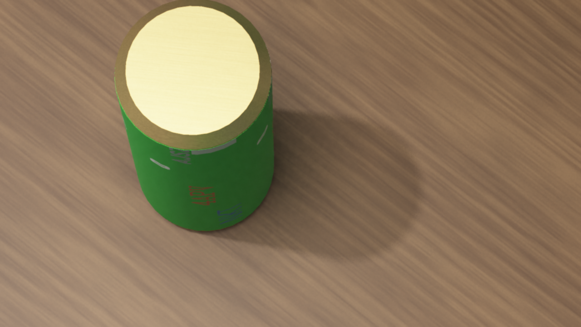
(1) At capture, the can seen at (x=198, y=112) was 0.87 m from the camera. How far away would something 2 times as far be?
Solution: It works out to 1.74 m.
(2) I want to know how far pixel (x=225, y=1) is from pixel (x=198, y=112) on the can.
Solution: 0.17 m
